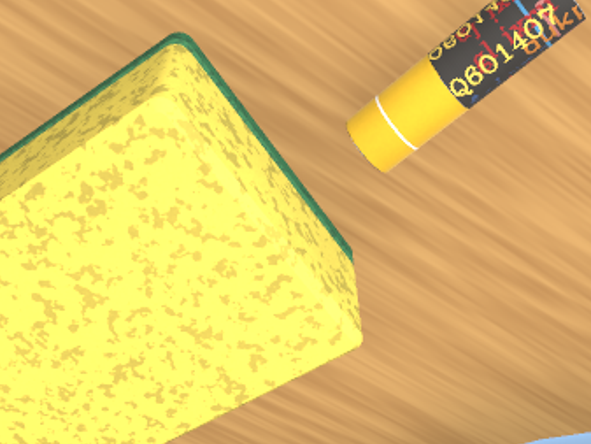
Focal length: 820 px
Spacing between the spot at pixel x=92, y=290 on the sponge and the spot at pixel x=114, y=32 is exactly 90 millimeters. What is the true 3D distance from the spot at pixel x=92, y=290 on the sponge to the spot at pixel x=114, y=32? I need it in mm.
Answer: 90 millimeters.
